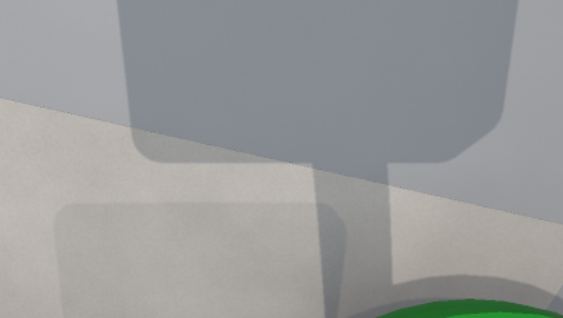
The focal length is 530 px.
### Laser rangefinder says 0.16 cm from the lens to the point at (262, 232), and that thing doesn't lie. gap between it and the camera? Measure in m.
It looks closer to 0.156 metres, so I'd double-check that 0.16 cm.

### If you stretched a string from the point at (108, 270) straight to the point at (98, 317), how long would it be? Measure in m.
0.018 metres

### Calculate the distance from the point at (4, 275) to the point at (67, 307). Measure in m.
0.021 metres

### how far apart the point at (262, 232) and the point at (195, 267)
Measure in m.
0.023 metres

